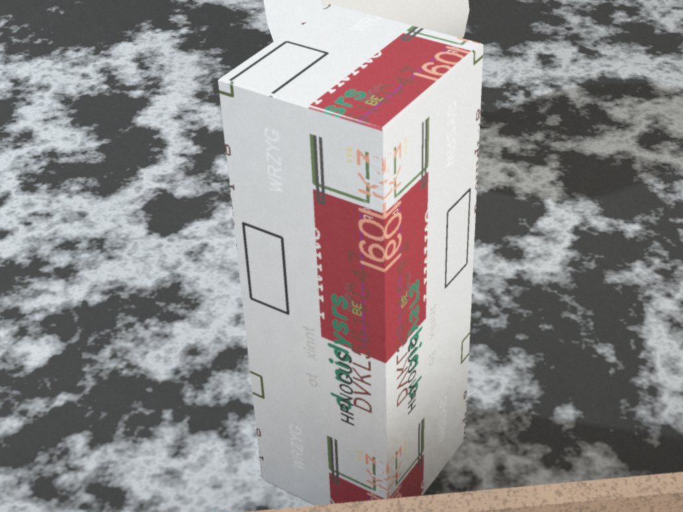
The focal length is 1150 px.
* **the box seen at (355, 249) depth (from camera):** 0.408 m
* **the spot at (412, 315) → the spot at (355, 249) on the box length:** 0.046 m
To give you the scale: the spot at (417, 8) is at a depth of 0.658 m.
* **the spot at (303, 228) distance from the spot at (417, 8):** 0.28 m
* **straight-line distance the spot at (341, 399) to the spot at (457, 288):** 0.065 m
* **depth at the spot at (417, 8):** 0.658 m
